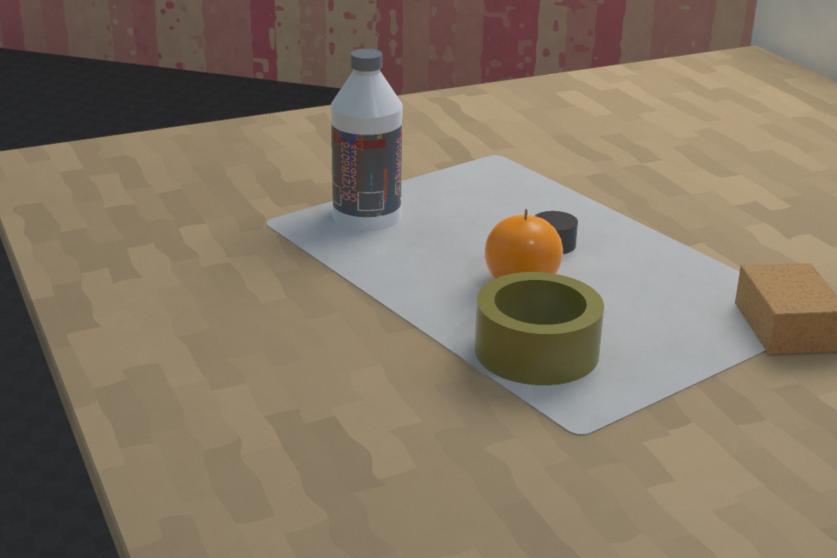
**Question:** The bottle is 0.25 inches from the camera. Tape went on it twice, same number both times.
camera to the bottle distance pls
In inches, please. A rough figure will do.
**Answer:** 0.25 inches can't be right. It looks like about 48 inches.

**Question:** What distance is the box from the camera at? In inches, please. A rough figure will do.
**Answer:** 41 inches from the camera.

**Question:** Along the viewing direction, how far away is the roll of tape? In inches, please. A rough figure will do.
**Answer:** The roll of tape sits about 39 inches away.

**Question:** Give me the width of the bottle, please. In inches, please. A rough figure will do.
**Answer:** 3 inches

